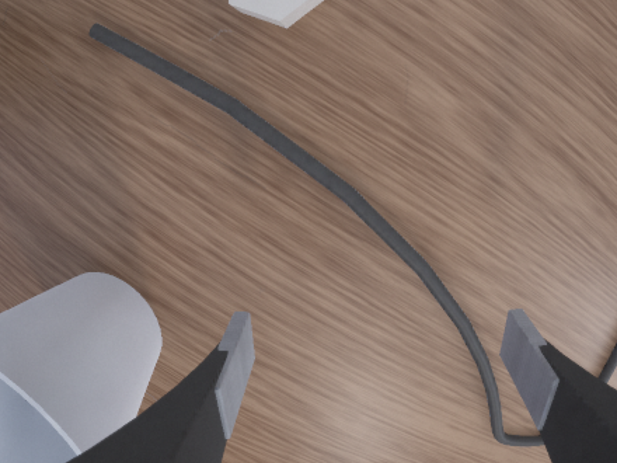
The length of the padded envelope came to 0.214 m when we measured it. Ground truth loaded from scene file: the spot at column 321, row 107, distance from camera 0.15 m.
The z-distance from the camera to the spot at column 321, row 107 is 0.15 m.
